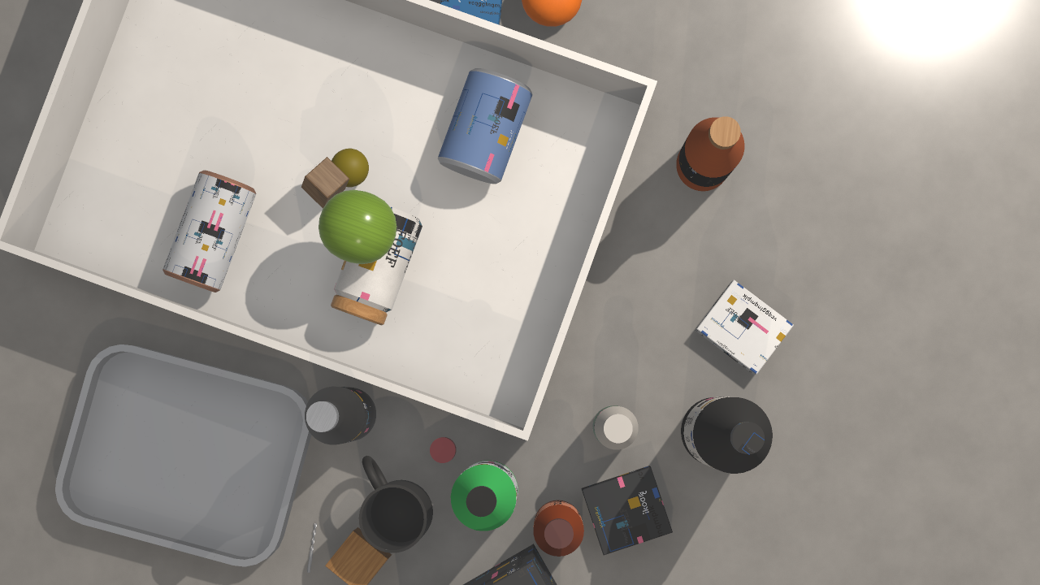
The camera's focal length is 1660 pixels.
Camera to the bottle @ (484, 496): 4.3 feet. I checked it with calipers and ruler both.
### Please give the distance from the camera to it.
4.3 feet

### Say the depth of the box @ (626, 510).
around 4.7 feet

